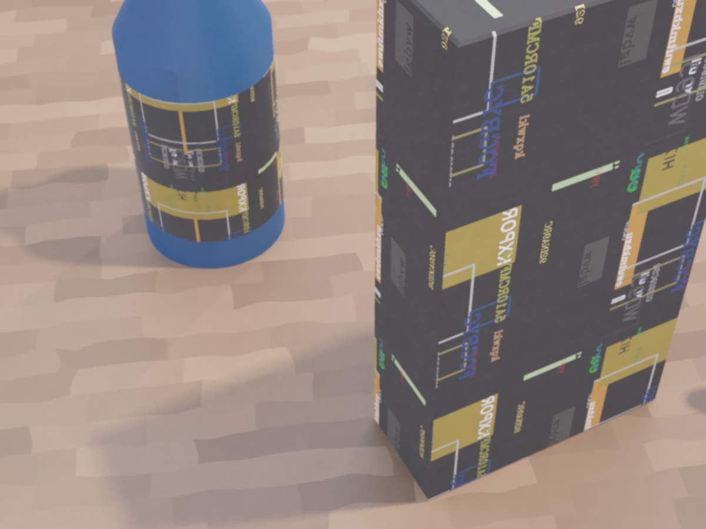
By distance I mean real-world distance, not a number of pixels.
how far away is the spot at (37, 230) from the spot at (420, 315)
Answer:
21.1 cm
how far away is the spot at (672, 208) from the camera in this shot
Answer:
33.8 cm
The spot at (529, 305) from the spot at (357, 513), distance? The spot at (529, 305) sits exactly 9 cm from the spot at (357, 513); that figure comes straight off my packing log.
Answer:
9 cm
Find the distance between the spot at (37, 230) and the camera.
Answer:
44.6 cm
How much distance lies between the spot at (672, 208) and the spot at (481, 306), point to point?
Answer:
6.1 cm
